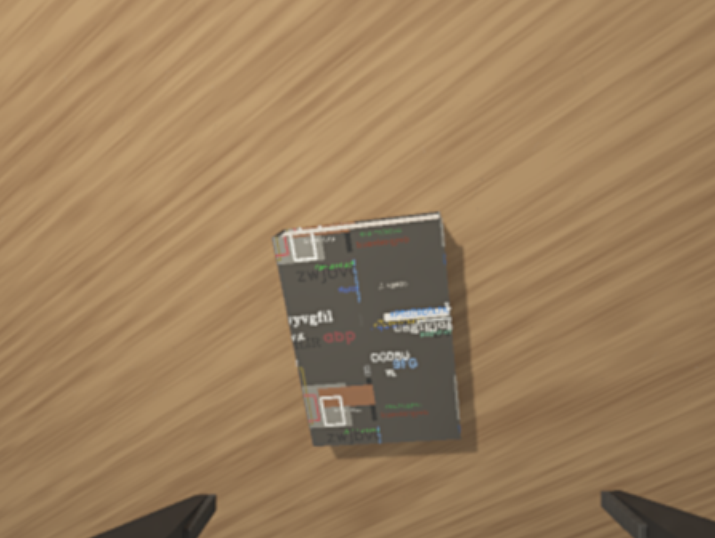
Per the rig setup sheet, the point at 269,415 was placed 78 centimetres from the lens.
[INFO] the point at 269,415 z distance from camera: 78 centimetres
